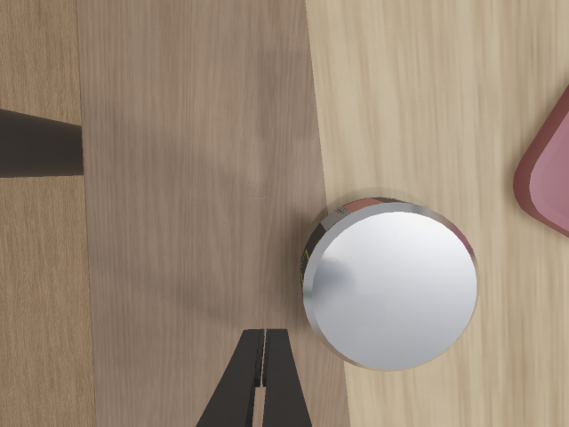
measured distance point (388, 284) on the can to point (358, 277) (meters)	0.014
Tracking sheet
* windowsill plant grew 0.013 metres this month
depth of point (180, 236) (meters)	0.179
